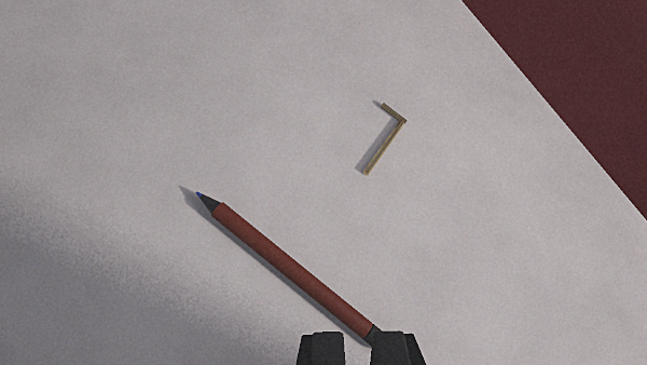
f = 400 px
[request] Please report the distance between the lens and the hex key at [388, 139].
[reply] 0.284 m
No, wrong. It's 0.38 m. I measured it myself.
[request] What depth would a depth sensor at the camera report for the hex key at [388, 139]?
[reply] 0.38 m
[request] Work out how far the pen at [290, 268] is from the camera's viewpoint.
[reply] 0.299 m
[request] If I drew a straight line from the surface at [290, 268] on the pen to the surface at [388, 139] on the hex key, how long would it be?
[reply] 0.157 m
